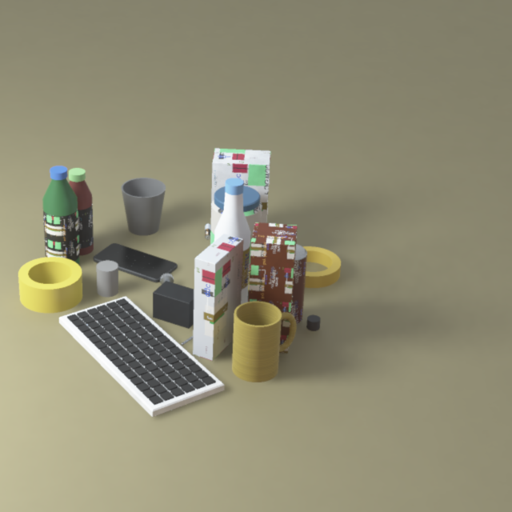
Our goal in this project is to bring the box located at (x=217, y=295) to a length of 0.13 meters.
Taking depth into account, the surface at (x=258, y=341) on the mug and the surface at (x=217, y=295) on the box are 0.1 meters apart.
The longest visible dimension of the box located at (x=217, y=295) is 0.2 meters.
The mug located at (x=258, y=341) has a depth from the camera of 1.84 meters.
